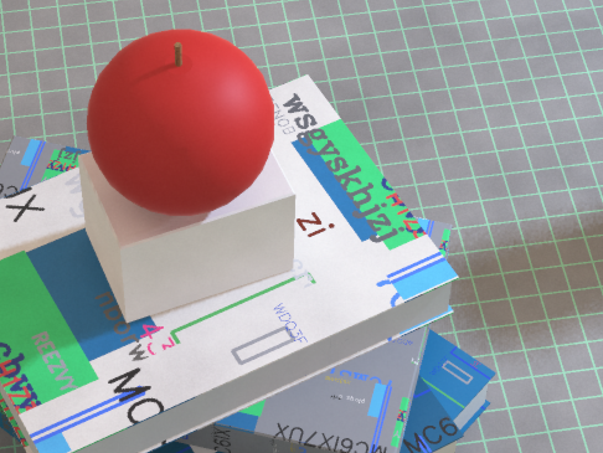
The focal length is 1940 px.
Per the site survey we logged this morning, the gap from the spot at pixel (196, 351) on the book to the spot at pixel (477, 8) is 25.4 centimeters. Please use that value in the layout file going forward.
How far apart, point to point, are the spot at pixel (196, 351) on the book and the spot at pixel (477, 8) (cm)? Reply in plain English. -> It's 25.4 centimeters.
